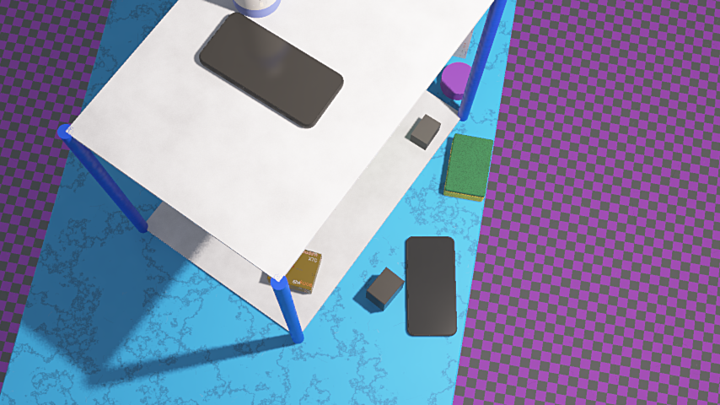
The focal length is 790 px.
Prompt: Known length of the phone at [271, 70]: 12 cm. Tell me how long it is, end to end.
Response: 12 cm

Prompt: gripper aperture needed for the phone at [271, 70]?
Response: 5.8 cm

